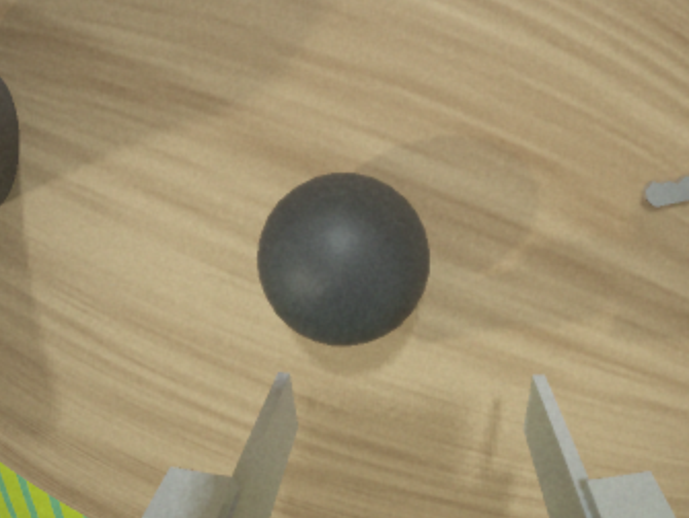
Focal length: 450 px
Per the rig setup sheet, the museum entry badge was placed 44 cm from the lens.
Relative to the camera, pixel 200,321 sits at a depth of 15 cm.
